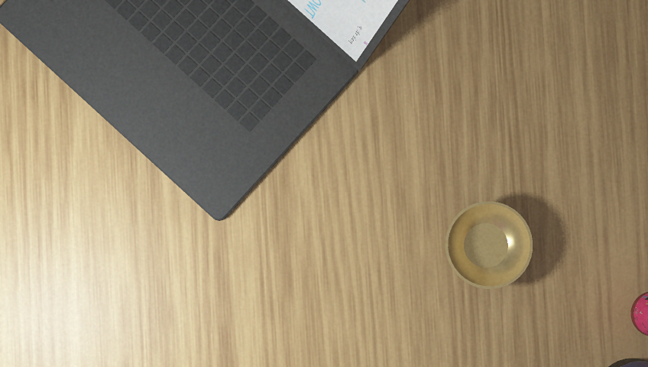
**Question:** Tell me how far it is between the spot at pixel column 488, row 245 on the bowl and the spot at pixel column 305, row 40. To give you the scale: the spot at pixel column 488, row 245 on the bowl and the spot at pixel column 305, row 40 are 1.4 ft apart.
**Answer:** 1.4 ft

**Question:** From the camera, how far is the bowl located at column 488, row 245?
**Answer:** 6.1 ft

